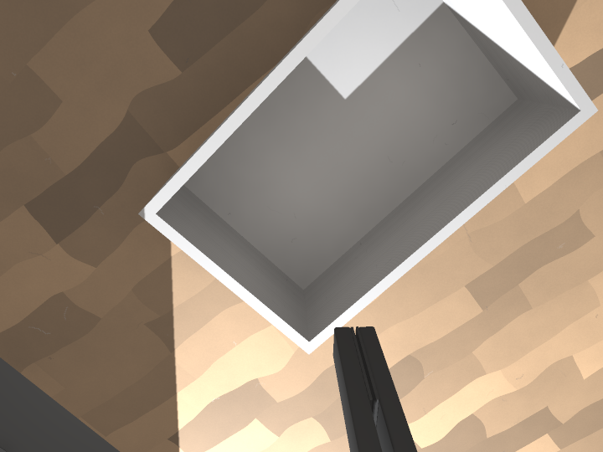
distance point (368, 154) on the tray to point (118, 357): 17.9 centimetres.
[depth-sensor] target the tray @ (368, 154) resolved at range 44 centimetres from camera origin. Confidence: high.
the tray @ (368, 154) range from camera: 44 centimetres.
